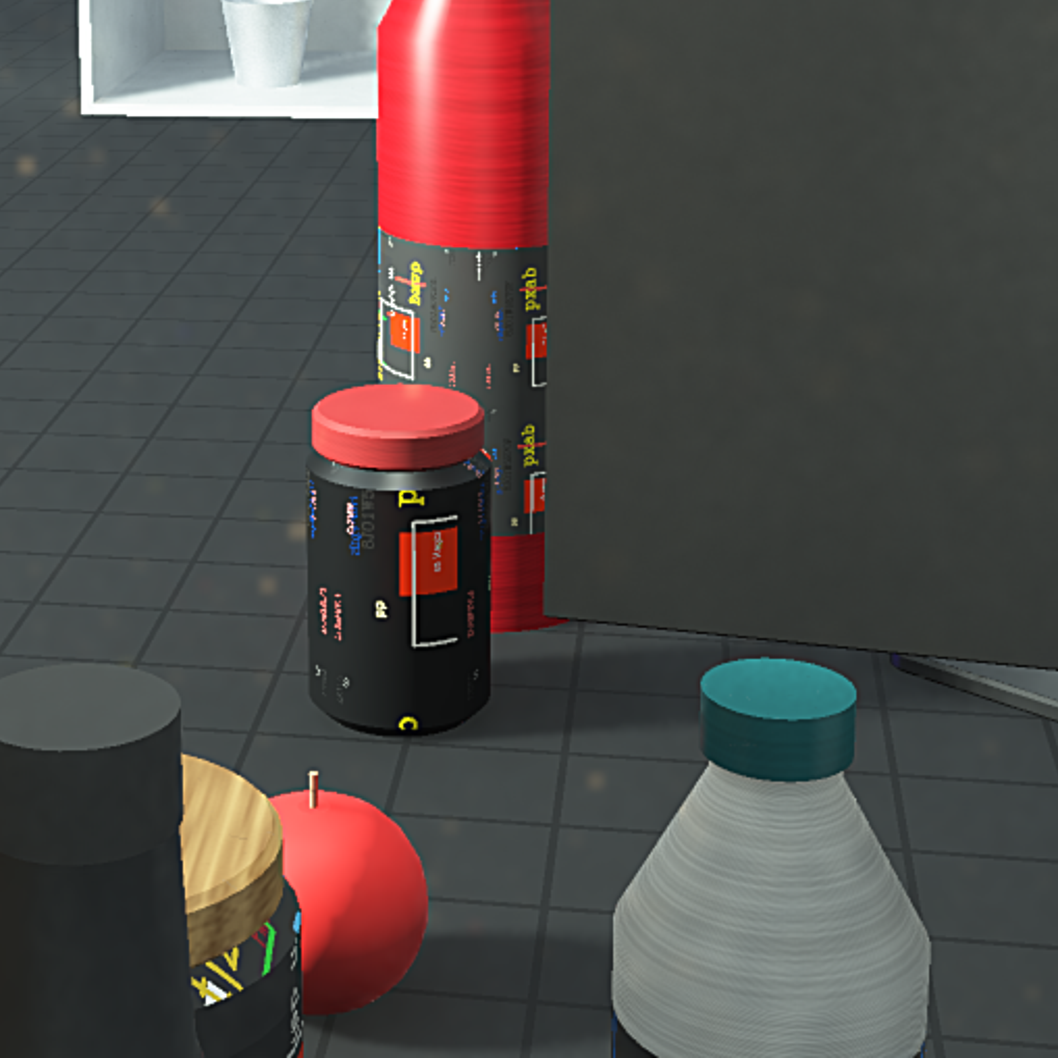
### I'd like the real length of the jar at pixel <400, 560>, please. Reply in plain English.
around 124 mm

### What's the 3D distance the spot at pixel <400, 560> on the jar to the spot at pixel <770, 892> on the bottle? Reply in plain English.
Looks like 380 mm.

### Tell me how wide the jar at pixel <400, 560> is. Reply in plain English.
It's about 63 mm across.

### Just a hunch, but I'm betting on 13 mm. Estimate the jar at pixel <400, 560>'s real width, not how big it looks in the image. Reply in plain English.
It measures about 63 mm.

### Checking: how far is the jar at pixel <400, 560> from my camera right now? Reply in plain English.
Around 854 mm.

